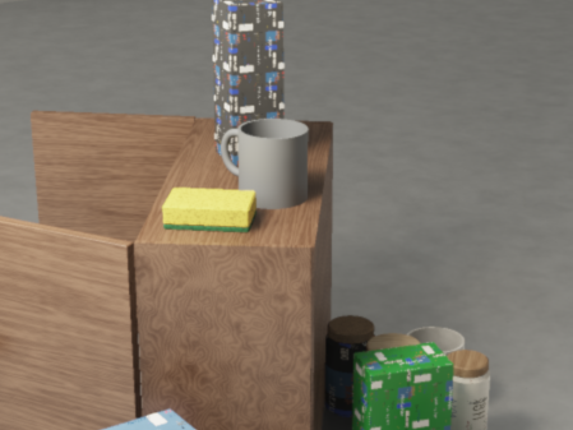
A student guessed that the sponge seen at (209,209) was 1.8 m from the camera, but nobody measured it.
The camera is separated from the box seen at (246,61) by 1.7 m.
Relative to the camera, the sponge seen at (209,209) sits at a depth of 1.52 m.
